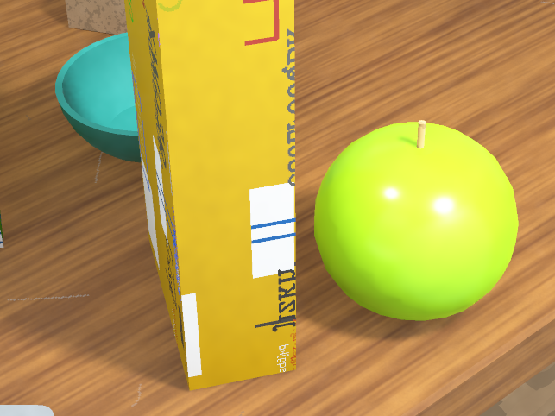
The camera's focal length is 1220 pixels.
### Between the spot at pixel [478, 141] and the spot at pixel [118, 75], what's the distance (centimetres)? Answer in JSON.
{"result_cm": 16.3}

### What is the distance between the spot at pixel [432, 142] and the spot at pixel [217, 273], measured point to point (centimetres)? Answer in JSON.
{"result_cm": 8.9}

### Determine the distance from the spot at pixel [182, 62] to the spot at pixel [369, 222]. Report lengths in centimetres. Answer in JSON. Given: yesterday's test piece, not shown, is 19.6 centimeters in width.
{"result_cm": 10.2}

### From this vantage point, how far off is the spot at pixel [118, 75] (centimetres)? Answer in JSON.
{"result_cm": 55}

